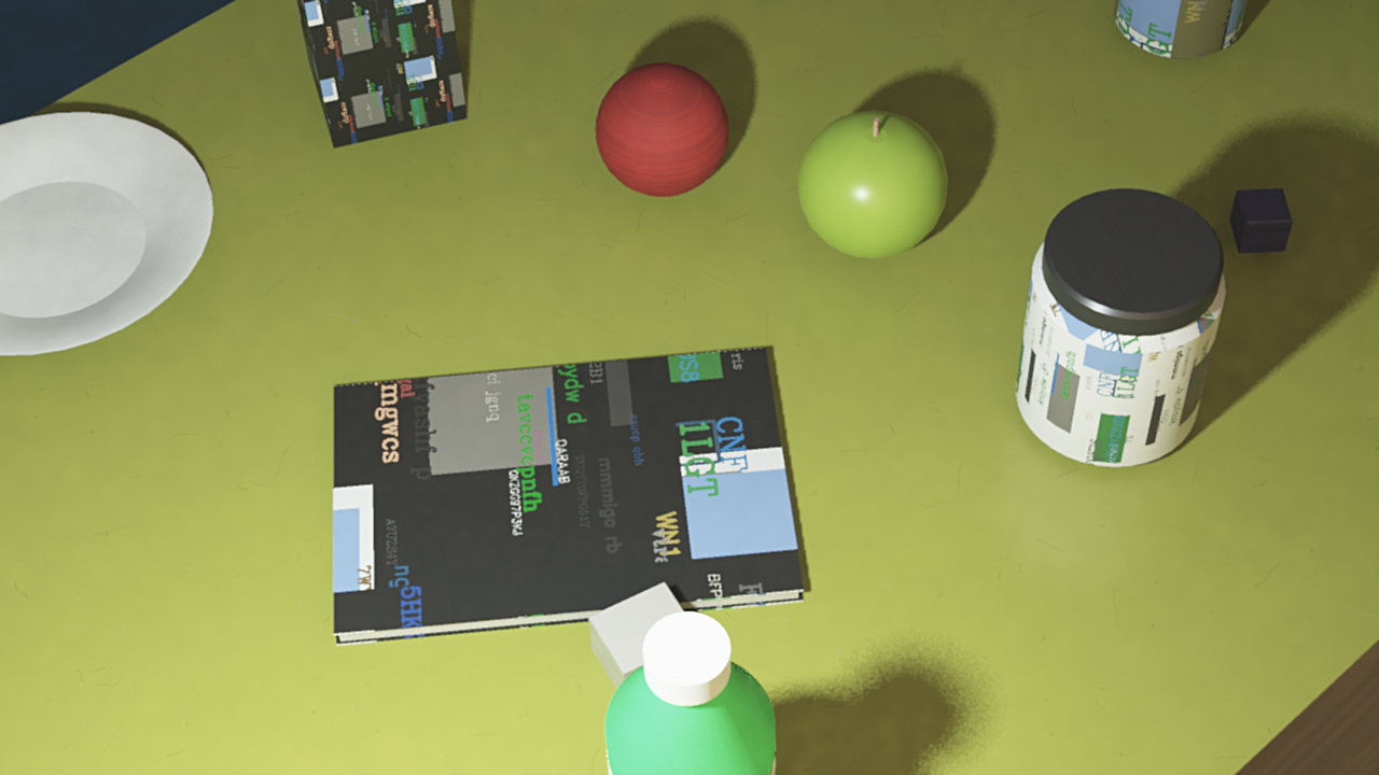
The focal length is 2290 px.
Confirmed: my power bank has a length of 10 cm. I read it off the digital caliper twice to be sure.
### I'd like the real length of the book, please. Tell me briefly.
20 cm end to end.

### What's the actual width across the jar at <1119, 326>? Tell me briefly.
Something like 8 cm.

